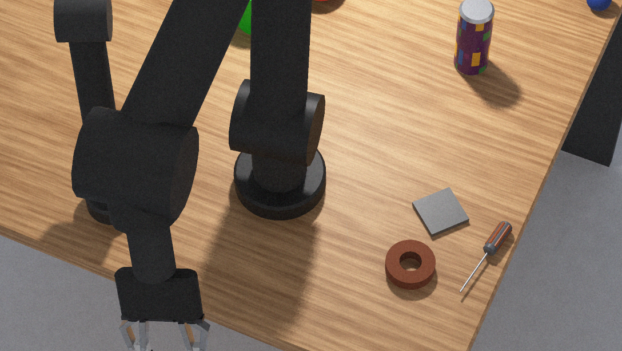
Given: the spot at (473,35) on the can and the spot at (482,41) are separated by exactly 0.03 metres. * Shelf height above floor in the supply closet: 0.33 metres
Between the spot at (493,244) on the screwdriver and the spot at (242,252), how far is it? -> around 0.49 metres
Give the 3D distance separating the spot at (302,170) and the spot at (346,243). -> around 0.17 metres
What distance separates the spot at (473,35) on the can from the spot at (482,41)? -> 0.03 metres
